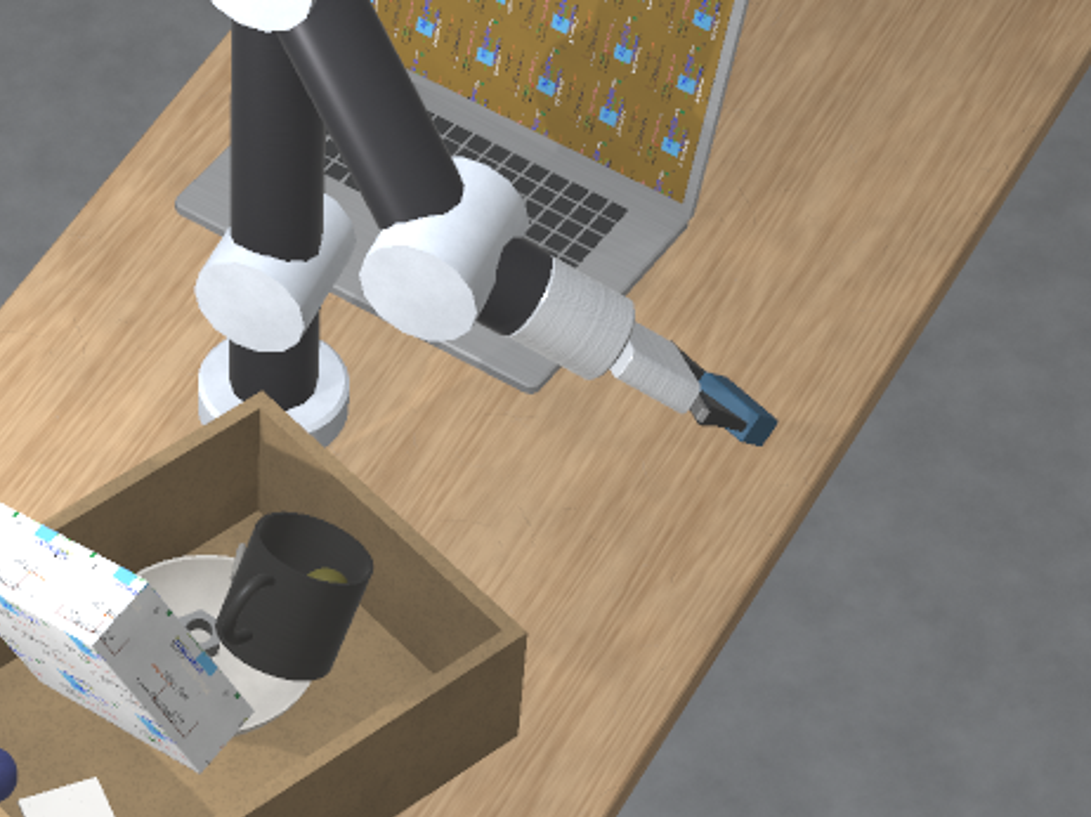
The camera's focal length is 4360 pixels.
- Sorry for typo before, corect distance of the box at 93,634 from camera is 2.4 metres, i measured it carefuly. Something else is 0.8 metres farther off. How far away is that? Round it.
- Going by the figure you gave, it's 3.2 metres.
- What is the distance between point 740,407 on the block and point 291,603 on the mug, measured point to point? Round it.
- As the crow flies, point 740,407 on the block to point 291,603 on the mug is 0.3 metres.
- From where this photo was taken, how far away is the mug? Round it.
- The camera is separated from the mug by 2.5 metres.
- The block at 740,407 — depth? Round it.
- The depth of the block at 740,407 is 2.6 metres.
